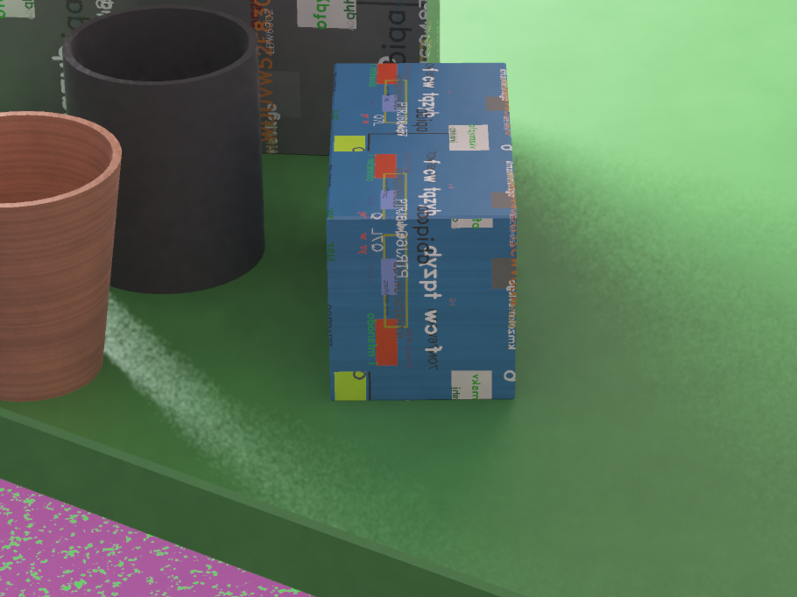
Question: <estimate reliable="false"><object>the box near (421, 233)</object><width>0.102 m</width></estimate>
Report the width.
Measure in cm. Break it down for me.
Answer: Distance ≈ 97.9 cm
Edge pixels: (327, 232), (516, 231)
Span in pixels = √((516 - 327)² + (232 - 231)²) = 189 px
Focal length ≈ 2950 px
Physical span = distance · span in pixels / focal length = 97.9 · 189 / 2950 = 6.3 cm
